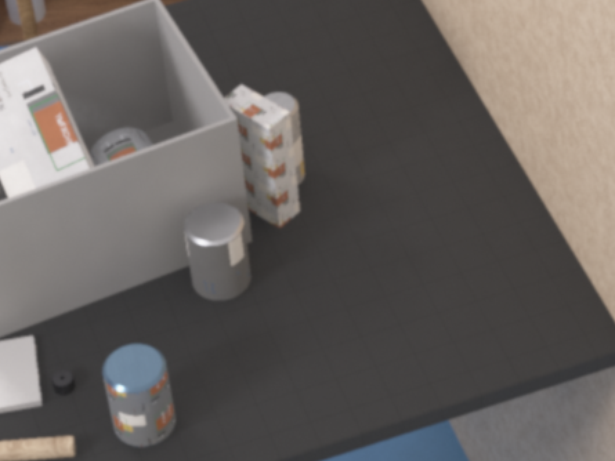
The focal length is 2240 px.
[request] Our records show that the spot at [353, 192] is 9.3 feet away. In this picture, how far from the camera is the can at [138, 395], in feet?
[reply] 8.2 feet.
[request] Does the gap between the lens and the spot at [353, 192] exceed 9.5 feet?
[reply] No.
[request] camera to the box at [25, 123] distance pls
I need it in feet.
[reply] 8.7 feet.
